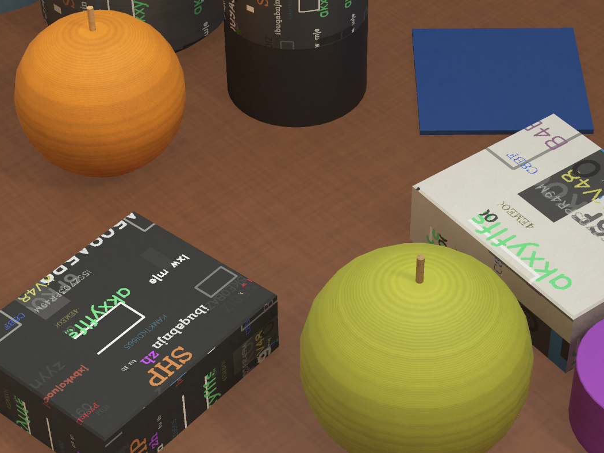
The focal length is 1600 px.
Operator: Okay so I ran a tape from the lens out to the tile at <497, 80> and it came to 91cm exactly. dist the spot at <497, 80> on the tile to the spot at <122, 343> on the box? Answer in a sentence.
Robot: From the spot at <497, 80> on the tile to the spot at <122, 343> on the box it is 30.3cm.
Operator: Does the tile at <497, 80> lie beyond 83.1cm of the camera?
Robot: Yes.
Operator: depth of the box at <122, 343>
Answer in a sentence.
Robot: The camera sees the box at <122, 343> at a depth of 71.8cm.
